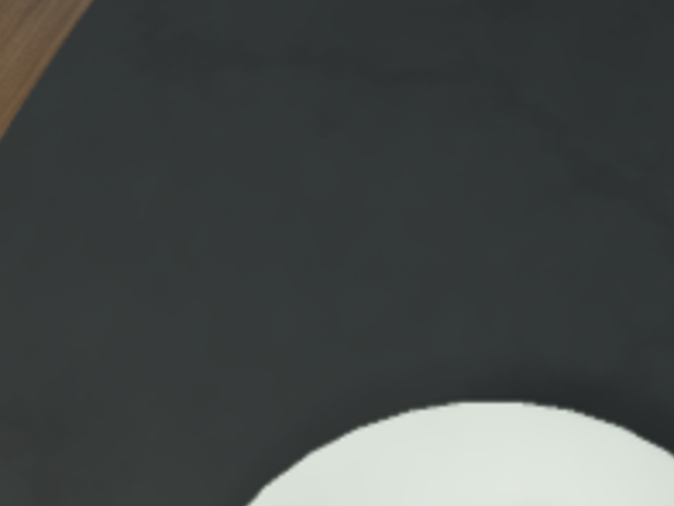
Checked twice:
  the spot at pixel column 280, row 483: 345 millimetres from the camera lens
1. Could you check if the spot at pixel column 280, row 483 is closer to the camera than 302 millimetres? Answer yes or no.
No.
